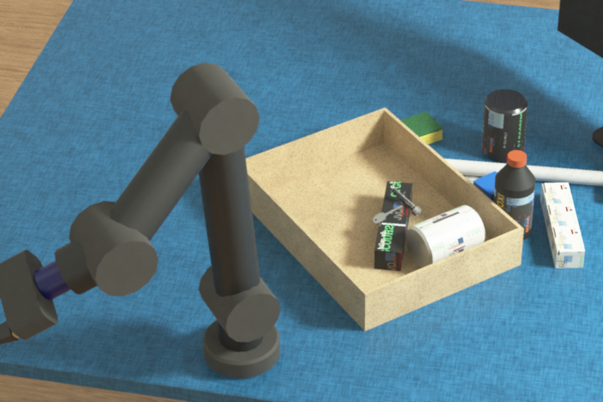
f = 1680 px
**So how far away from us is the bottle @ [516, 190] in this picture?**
Around 2.69 m

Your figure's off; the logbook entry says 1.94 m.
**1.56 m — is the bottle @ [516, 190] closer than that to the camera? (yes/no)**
No

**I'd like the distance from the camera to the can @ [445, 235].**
Around 1.92 m

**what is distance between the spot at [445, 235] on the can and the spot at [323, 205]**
Around 0.19 m

